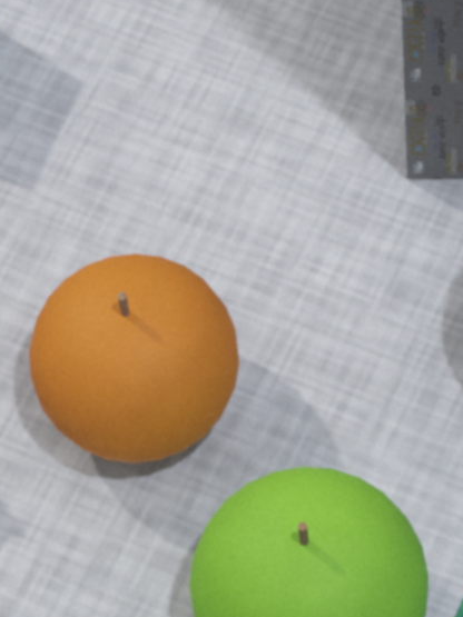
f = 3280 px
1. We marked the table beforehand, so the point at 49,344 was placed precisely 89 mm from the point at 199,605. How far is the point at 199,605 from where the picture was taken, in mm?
886 mm from the camera.
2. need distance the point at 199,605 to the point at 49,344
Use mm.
I get 89 mm.
